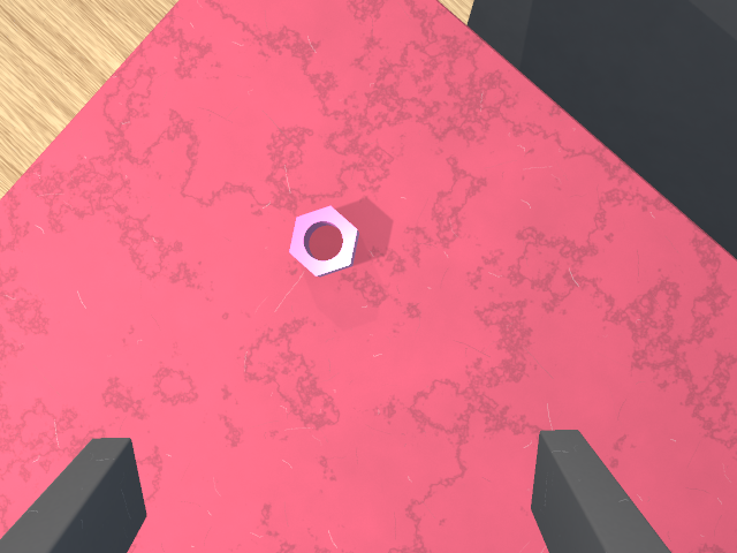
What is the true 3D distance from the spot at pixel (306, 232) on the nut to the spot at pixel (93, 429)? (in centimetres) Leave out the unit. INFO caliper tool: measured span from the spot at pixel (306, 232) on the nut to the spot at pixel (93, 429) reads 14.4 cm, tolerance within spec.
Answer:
14.4
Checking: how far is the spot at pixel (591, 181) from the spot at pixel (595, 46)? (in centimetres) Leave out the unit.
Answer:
43.6
